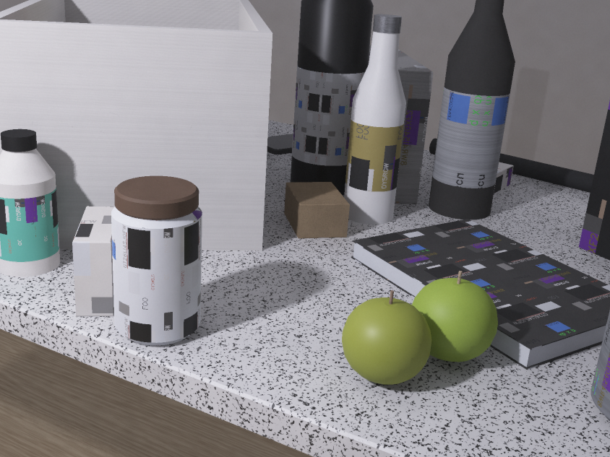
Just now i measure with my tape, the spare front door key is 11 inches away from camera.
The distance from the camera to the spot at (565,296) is 26.3 inches.
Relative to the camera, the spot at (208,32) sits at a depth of 26.8 inches.
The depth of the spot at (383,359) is 20.5 inches.
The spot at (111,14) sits 39.7 inches from the camera.
